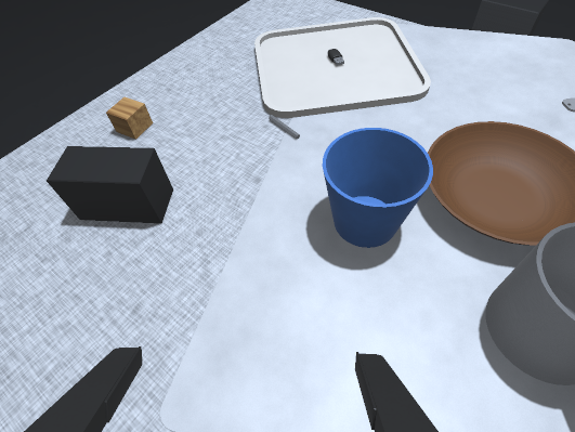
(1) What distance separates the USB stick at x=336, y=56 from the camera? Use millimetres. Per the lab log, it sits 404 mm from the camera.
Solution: 404 mm.
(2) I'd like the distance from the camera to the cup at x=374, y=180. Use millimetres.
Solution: The camera is 286 mm from the cup at x=374, y=180.
